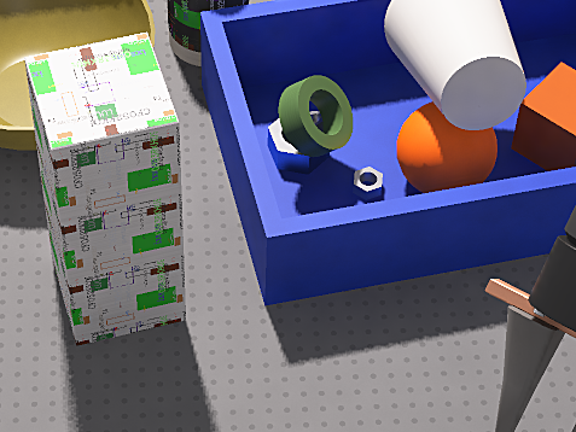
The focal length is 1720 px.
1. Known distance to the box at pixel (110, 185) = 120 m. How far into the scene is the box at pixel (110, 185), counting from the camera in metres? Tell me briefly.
120 m can't be right. It looks like about 0.994 m.
